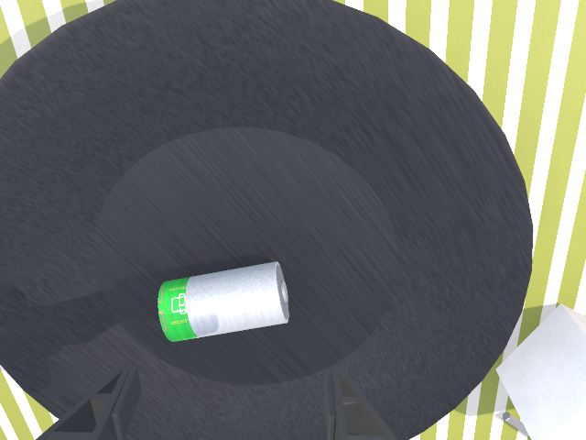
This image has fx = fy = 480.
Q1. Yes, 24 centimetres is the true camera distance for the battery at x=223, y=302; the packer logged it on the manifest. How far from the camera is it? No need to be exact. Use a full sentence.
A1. The battery at x=223, y=302 is at a depth of 24 centimetres.

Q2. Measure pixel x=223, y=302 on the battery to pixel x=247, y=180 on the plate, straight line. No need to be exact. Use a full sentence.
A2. A string stretched from pixel x=223, y=302 on the battery to pixel x=247, y=180 on the plate would measure 6 centimetres.

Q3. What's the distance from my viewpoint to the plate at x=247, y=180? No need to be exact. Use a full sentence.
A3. Relative to the camera, the plate at x=247, y=180 sits at a depth of 24 centimetres.

